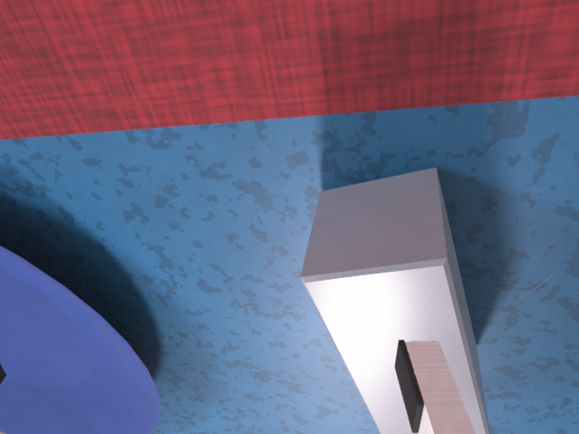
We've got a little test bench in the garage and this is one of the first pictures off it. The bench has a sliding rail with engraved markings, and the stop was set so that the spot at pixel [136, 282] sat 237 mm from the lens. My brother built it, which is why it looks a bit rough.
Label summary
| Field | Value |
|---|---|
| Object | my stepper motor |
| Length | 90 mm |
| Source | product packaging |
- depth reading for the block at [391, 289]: 131 mm
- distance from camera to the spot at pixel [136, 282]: 237 mm
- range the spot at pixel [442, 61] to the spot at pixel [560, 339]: 147 mm
